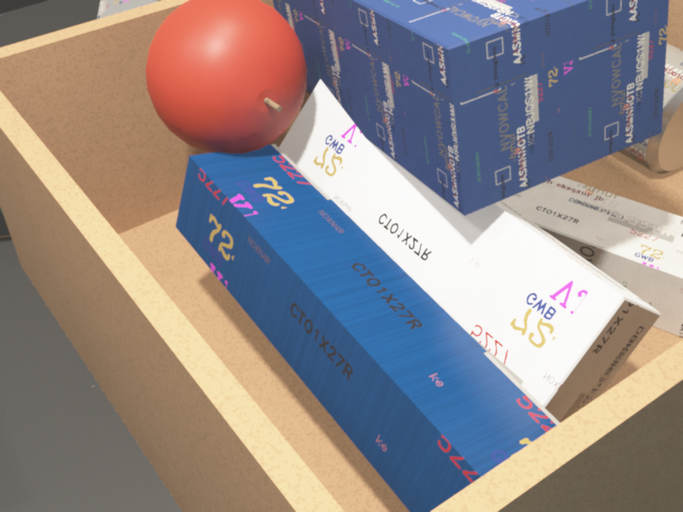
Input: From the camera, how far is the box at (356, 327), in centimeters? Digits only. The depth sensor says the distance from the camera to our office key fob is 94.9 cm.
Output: 30.5
